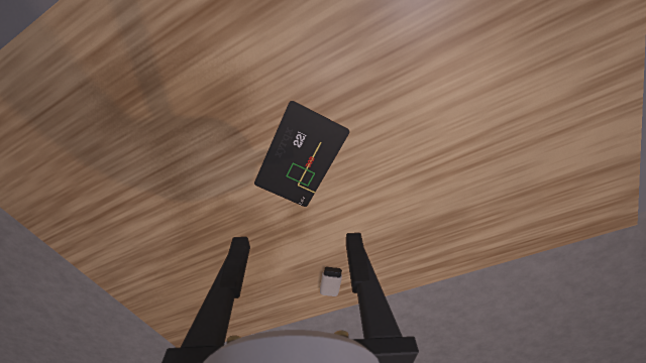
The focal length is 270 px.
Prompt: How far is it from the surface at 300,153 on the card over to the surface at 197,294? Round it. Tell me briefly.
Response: Around 23 cm.

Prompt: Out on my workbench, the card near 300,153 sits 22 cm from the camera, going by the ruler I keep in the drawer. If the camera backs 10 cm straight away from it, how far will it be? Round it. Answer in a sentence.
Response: It works out to 32 cm.

